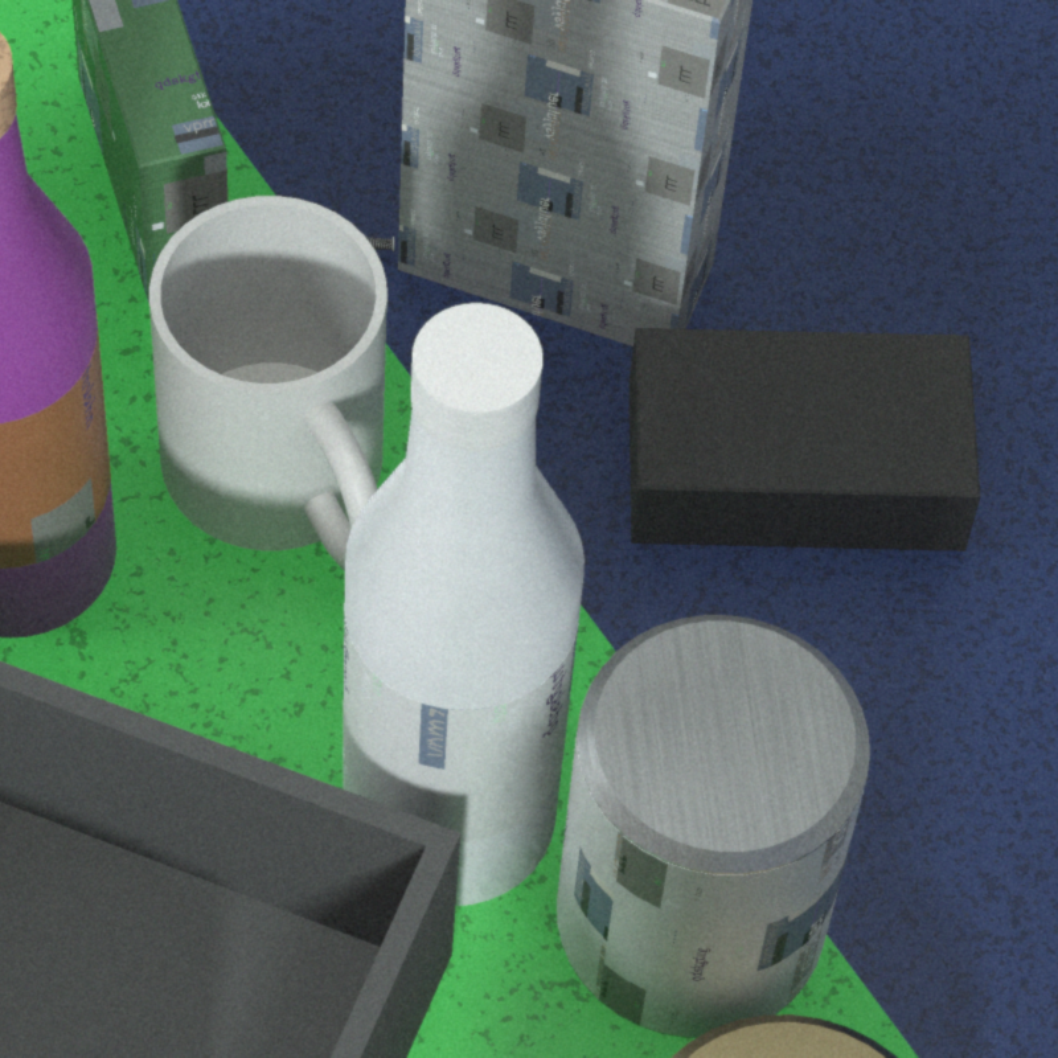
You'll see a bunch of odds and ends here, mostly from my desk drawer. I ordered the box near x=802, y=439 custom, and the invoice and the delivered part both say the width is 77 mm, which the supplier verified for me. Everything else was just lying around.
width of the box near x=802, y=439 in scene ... 77 mm.
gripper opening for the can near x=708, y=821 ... 88 mm.
